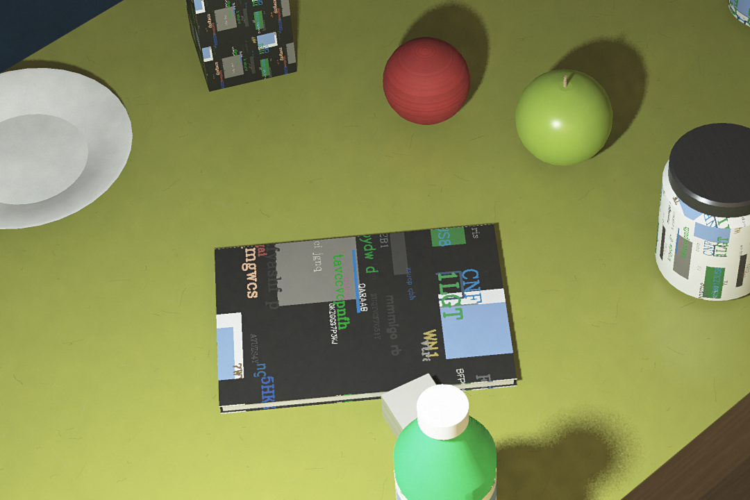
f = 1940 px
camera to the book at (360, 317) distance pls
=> About 136.4 centimetres from the camera.
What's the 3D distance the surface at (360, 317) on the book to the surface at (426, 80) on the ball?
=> Close to 19.5 centimetres.
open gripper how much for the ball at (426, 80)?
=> 6.5 centimetres wide.
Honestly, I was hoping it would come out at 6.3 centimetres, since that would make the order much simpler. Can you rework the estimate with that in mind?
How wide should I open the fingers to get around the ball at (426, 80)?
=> About 6.5 centimetres.
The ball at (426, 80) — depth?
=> I'd say 144.1 centimetres.
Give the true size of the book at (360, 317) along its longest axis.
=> Maybe 20.3 centimetres.
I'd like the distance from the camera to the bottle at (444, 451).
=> I'd estimate 113.2 centimetres.
